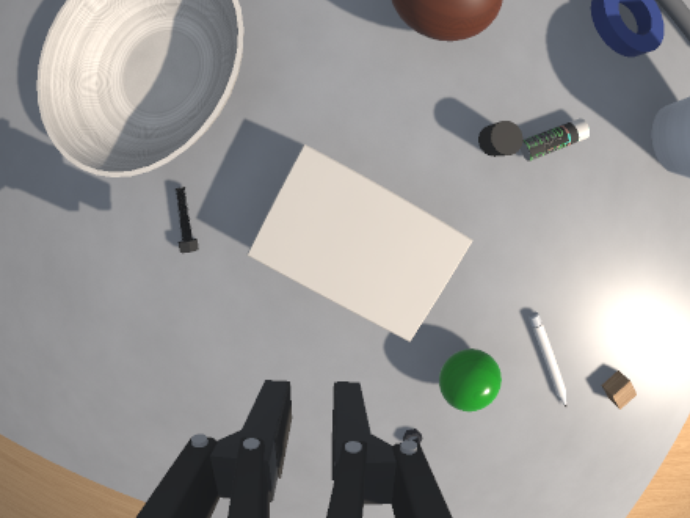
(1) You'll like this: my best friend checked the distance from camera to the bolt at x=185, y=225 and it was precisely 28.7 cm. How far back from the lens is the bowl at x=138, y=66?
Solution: 26.7 cm
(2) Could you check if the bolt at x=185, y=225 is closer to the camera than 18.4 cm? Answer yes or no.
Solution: no
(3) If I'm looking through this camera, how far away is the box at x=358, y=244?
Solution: 25.8 cm
